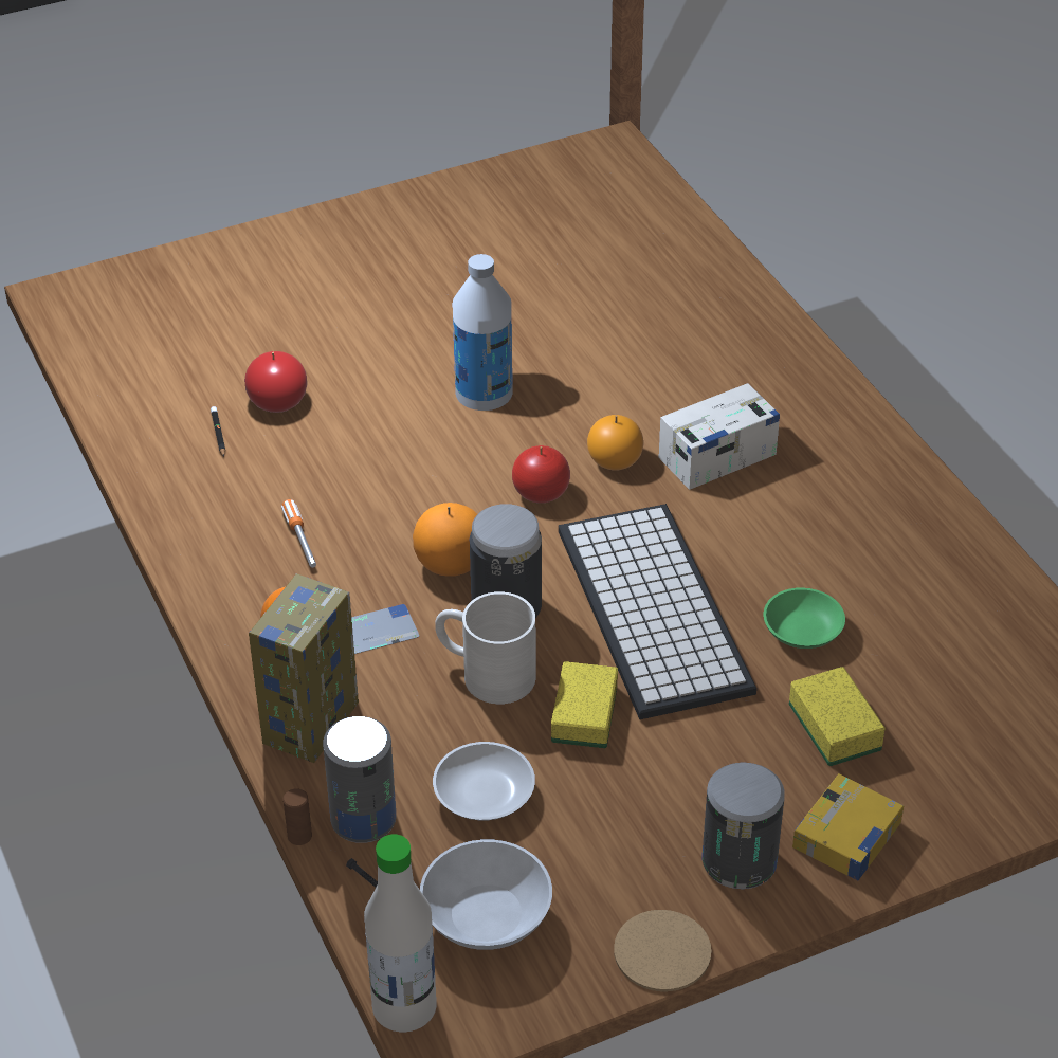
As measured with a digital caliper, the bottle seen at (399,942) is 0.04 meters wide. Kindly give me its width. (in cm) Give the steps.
Physical span = 4.0 cm (from the question)
There's nothing to calculate: the width is 4.0 cm.
